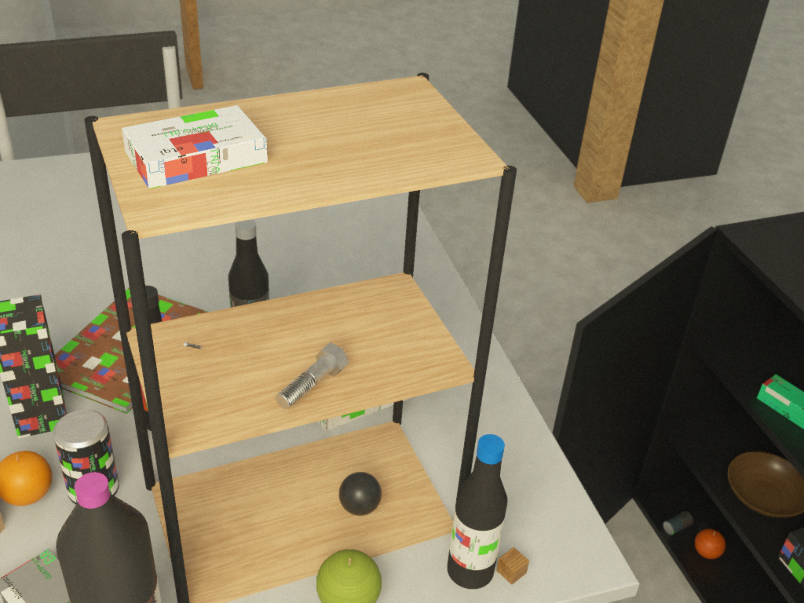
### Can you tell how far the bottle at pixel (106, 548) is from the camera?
90.9 cm

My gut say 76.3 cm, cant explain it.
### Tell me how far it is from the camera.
90.9 cm

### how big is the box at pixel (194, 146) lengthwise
12 cm

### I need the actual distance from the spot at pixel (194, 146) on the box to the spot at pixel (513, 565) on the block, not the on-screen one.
65.6 cm

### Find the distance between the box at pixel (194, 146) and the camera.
86.6 cm

